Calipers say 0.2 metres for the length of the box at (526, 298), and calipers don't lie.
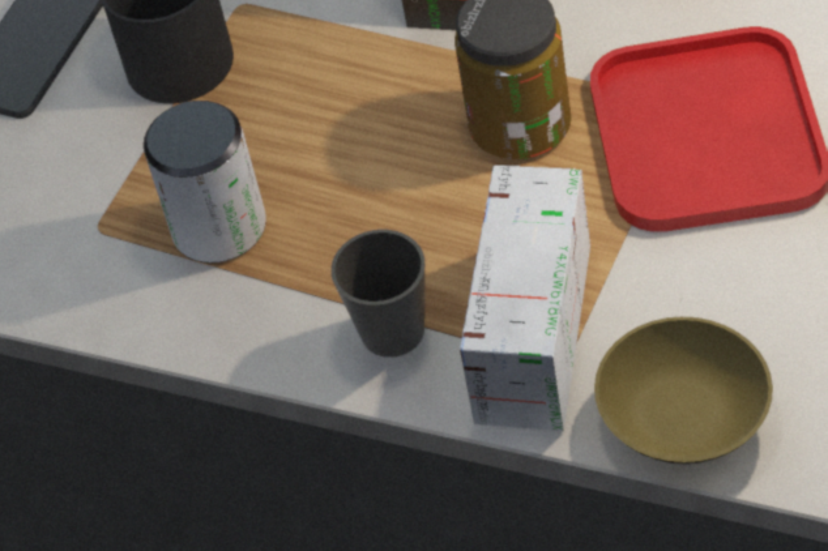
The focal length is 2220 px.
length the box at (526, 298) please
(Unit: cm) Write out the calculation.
True size = 20.0 cm, as given
There's nothing to calculate: the length is 20.0 cm.
